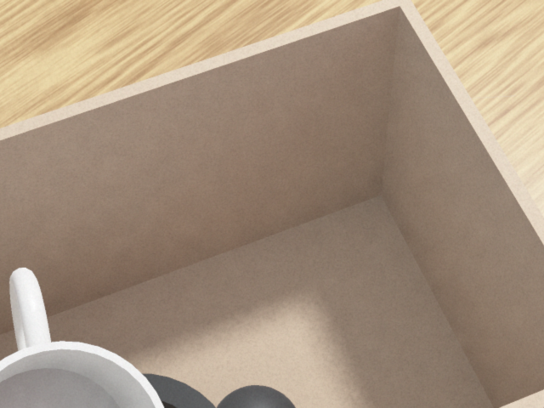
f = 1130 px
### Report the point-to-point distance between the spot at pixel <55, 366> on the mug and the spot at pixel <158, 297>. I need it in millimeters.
Approximately 122 mm.

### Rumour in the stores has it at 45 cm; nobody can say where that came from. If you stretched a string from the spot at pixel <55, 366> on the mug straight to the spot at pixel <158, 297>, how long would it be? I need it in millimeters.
Approximately 122 mm.

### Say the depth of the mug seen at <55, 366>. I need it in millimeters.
Approximately 512 mm.

